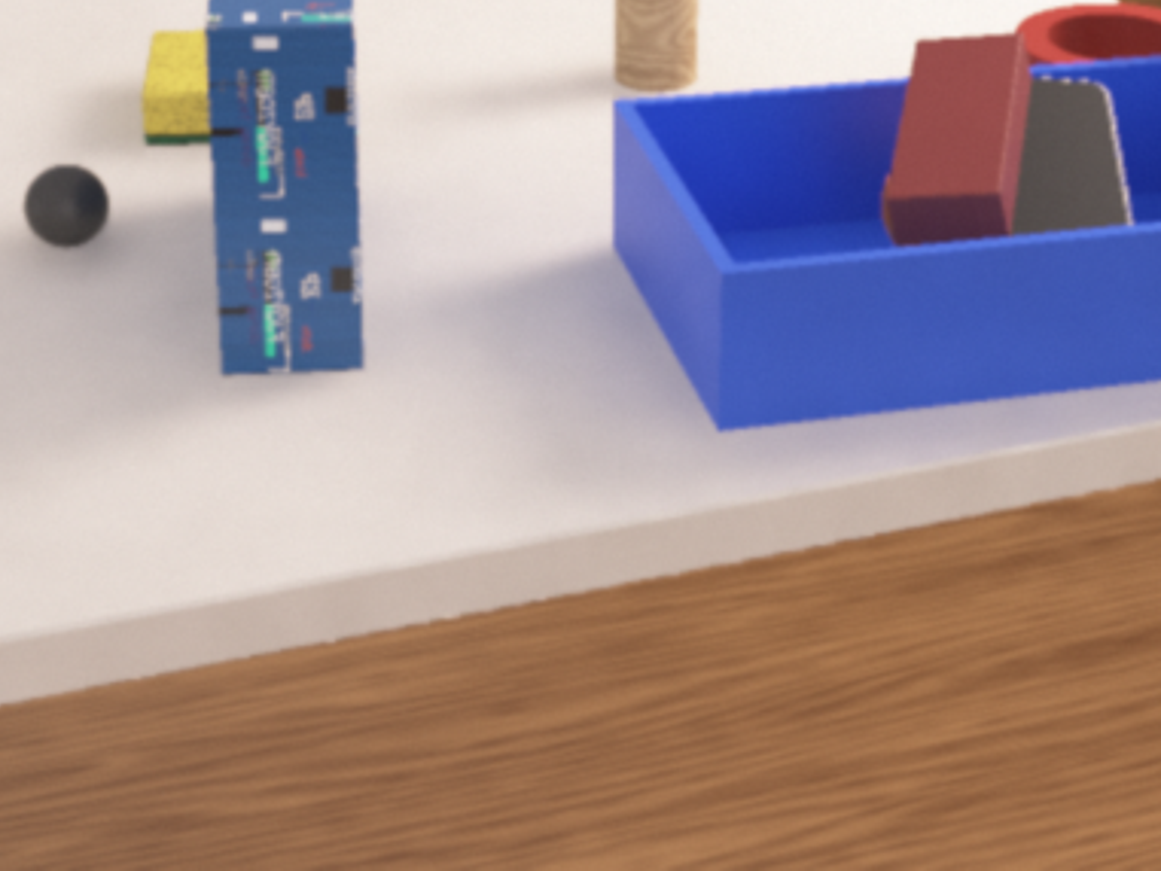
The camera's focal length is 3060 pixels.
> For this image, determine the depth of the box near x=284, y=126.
1.3 m
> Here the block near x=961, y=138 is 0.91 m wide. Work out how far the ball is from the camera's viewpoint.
1.43 m
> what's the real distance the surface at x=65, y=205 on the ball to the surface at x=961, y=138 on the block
0.42 m
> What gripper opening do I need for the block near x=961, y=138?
I think there's been a mix-up: it looks like 0.06 m, not 0.91 m.
